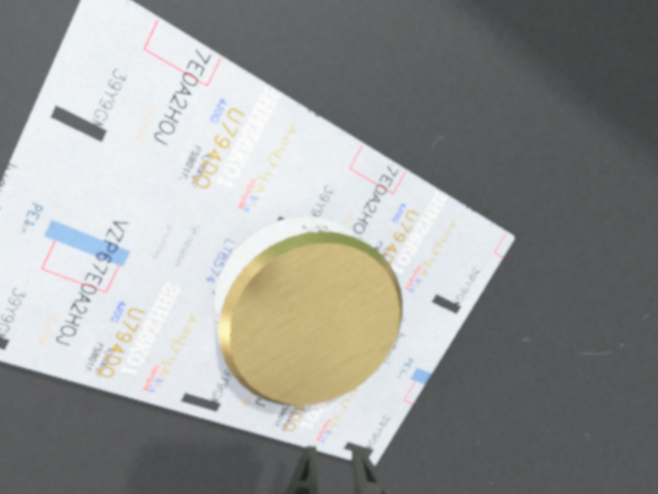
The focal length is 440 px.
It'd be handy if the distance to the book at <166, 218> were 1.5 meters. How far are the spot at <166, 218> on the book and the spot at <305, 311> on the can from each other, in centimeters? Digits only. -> 7.4
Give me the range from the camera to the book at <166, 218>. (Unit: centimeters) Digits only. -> 19.3
